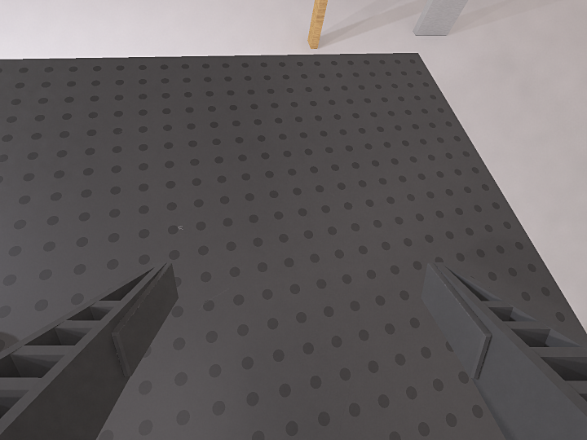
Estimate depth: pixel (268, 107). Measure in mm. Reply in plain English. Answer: About 261 millimetres from the camera.
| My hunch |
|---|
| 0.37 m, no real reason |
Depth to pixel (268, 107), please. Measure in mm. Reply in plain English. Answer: Estimated at 261 millimetres.
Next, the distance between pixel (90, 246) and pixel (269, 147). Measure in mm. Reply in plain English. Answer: Roughly 142 millimetres.
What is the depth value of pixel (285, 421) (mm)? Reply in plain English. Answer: About 159 millimetres from the camera.
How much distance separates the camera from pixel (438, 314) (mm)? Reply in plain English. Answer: I'd estimate 89 millimetres.
